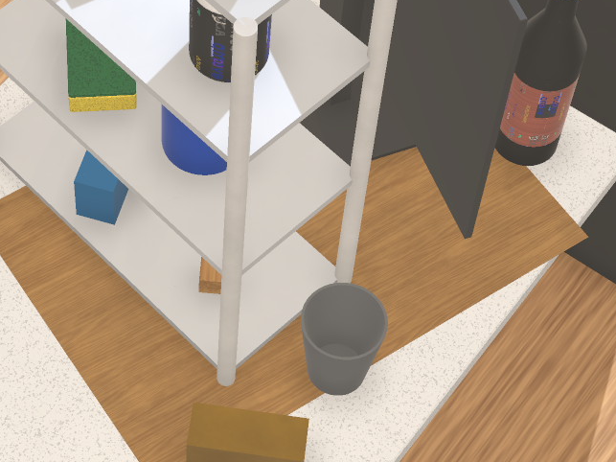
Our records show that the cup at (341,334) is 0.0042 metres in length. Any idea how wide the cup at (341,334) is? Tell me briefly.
0.09 metres, roughly.
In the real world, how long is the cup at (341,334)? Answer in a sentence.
It looks closer to 0.12 metres, so I'd double-check that 0.0042 metres.
